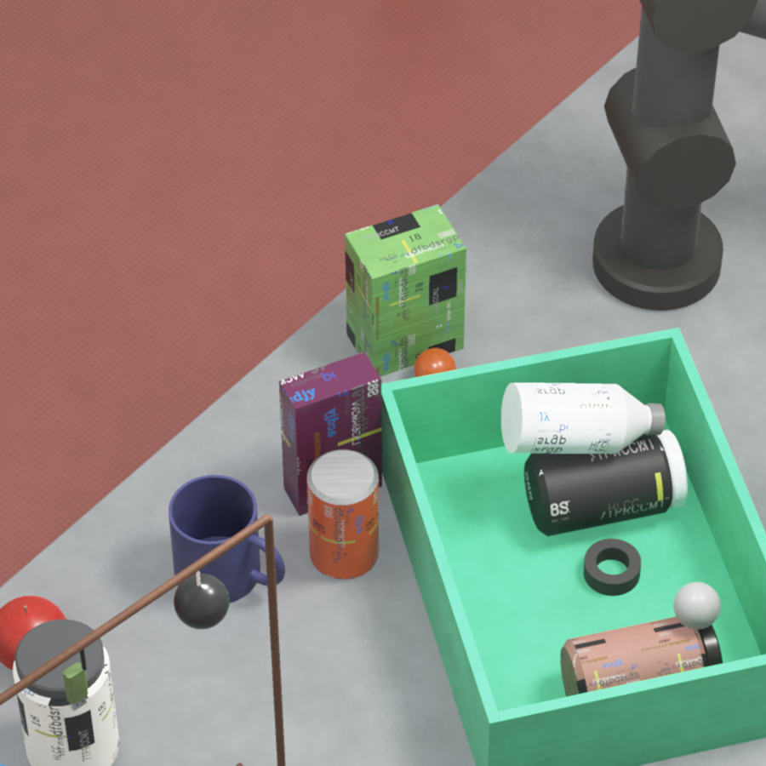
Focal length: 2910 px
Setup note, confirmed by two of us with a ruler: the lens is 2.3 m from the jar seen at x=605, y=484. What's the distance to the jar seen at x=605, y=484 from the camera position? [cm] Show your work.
Depth ≈ 230.0 cm (given)
So the depth is 230.0 cm.
